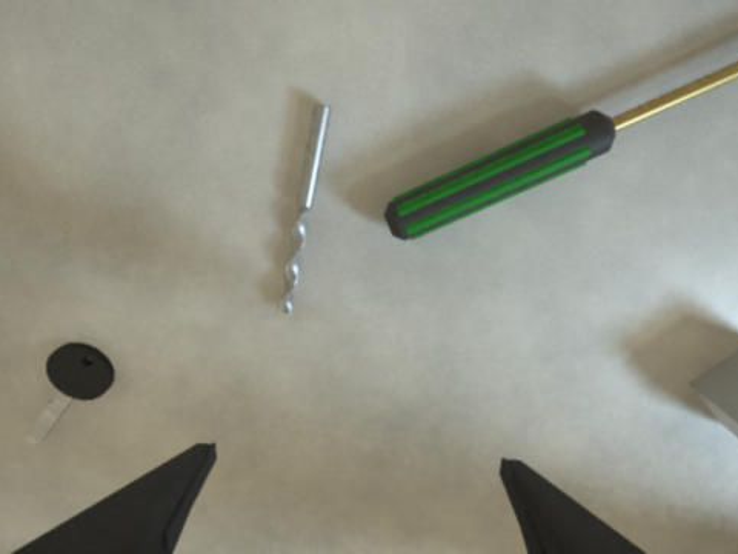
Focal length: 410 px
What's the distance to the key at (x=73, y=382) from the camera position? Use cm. 17 cm
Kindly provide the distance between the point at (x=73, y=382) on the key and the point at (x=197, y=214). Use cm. 9.1 cm
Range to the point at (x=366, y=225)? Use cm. 15 cm
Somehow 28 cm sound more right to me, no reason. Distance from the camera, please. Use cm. 15 cm
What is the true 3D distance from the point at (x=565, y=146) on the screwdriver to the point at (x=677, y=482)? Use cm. 17 cm
